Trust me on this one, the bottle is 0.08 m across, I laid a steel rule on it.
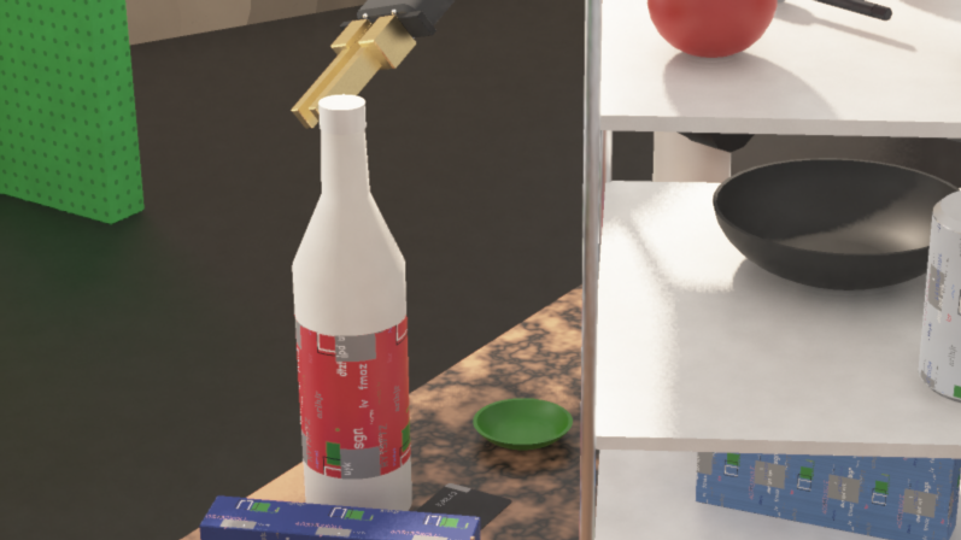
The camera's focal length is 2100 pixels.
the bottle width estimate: 0.08 m.
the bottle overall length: 0.31 m.
